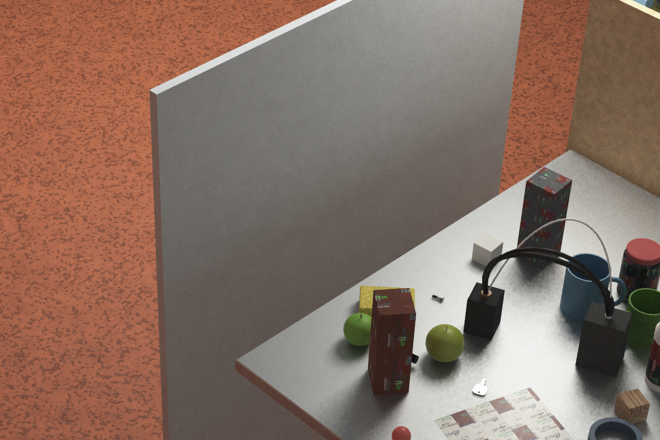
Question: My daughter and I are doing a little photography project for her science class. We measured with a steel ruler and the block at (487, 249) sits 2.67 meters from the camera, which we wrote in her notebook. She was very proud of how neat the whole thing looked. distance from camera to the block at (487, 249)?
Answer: 2.67 meters

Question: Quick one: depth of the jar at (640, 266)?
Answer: 2.58 meters

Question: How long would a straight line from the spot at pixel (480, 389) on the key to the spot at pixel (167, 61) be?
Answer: 2.06 meters

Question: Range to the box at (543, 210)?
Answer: 2.62 meters

